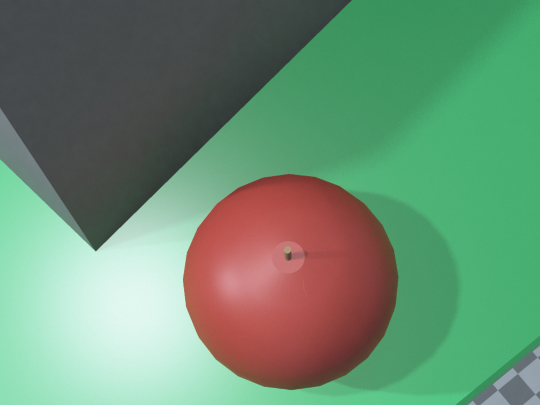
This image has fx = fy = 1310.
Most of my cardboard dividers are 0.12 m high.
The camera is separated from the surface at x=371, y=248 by 0.47 m.
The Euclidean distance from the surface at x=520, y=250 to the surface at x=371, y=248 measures 0.09 m.
